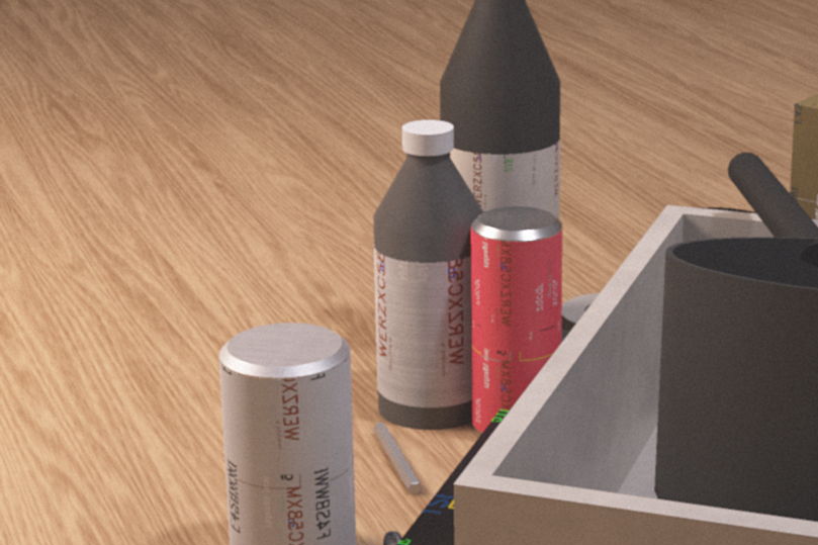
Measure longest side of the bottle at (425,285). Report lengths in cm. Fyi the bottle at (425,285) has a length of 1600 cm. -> It looks closer to 18.6 cm, so I'd double-check that 1600 cm.
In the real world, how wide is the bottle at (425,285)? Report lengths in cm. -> Maybe 5.8 cm.
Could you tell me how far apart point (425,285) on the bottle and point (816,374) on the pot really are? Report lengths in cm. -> My estimate is 36.5 cm.
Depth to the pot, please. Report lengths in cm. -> Approximately 81.7 cm.
